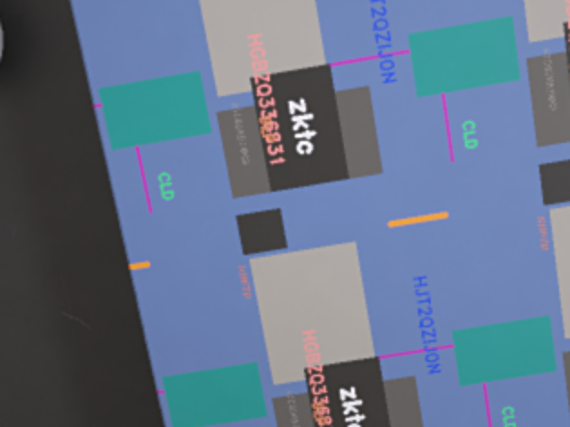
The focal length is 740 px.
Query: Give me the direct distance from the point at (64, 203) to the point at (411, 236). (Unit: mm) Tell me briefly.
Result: Somewhere around 126 mm.
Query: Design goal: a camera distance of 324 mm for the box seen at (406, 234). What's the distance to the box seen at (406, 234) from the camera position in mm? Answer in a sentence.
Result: I'd say 202 mm.
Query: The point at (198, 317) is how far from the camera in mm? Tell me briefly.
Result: About 209 mm from the camera.
